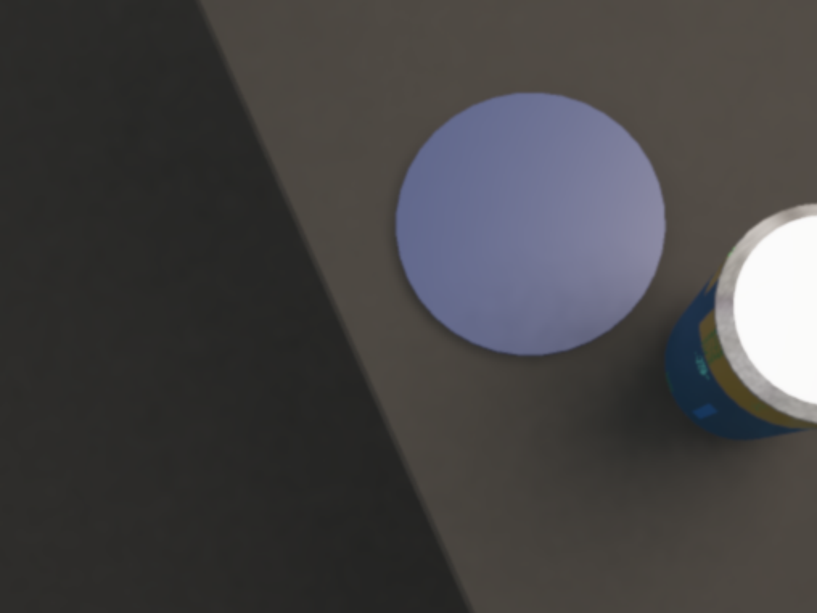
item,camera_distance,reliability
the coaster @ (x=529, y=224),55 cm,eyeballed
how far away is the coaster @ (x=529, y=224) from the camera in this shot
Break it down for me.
Physical span ~ 9.7 cm
Opposite edges: (398, 224), (663, 224)
Span in the image = 663 - 398 = 265 px
Focal length ~ 1100 px
Depth = focal length * physical span / span in the image = 1100 * 9.7 / 265 = 40.3 cm
